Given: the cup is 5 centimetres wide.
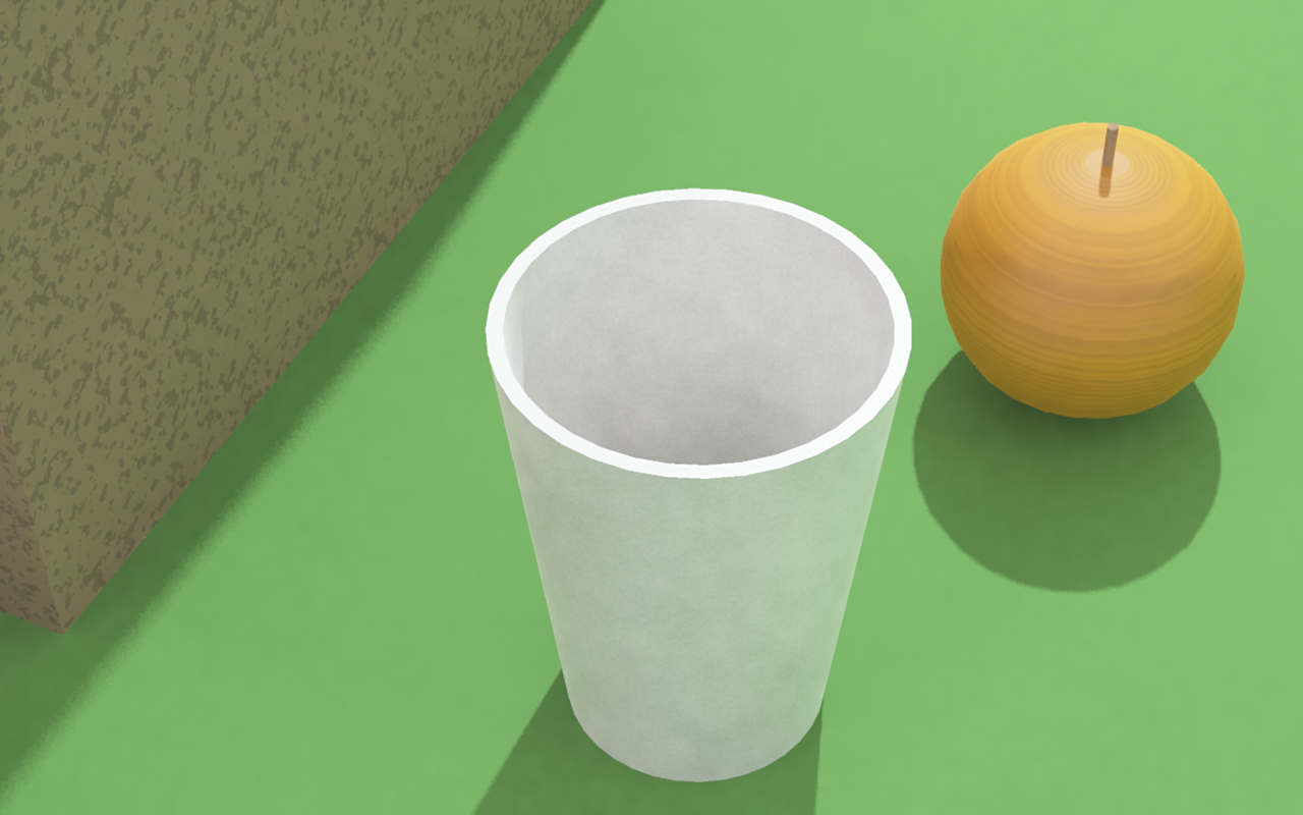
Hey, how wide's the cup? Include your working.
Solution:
Actual size = 5.0 cm (your figure)
There's nothing to calculate: the width is 5.0 cm.
